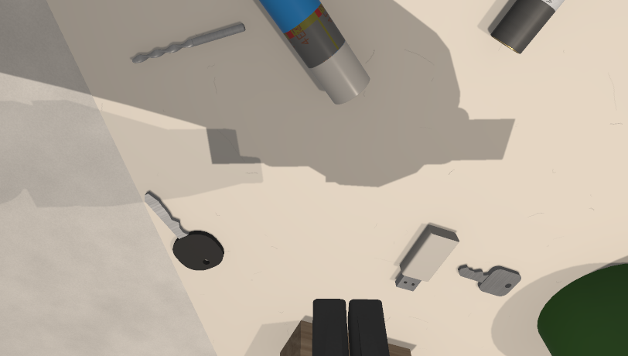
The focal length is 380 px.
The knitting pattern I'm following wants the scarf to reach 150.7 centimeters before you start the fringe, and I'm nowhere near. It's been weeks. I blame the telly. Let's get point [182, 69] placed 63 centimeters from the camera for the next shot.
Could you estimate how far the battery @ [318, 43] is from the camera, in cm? 14.5
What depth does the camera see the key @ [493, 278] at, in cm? 23.7
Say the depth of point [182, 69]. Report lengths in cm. 16.7
